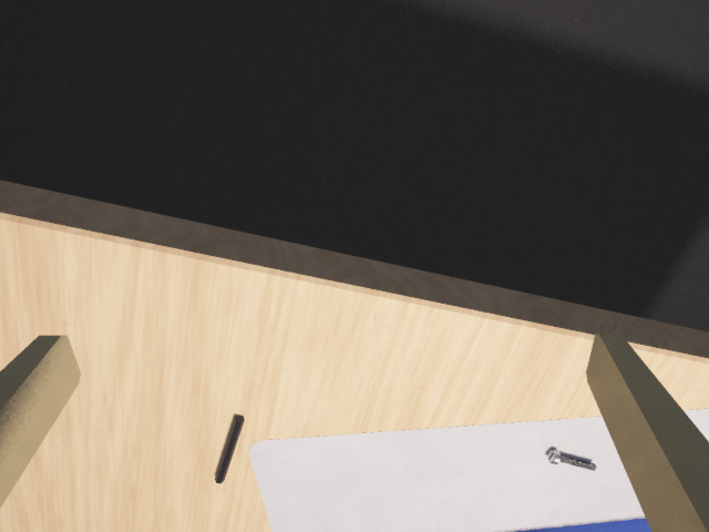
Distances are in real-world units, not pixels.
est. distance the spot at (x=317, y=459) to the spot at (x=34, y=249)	18 cm.
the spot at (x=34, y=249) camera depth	25 cm.
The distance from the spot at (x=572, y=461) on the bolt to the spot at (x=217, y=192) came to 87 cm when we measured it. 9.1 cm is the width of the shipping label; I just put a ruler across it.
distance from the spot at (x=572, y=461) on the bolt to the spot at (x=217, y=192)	87 cm.
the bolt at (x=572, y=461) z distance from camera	29 cm.
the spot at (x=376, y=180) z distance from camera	103 cm.
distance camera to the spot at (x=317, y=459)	30 cm.
